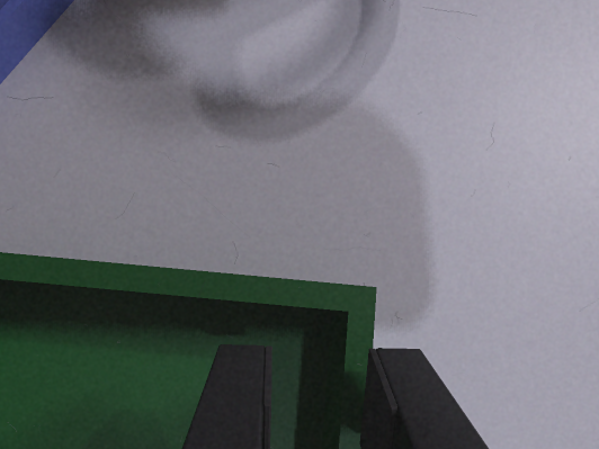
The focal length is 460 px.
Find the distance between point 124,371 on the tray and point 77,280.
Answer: 3.7 centimetres
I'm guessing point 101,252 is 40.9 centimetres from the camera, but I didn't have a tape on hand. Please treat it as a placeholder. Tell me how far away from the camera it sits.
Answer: 13.1 centimetres
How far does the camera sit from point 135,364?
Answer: 12.4 centimetres
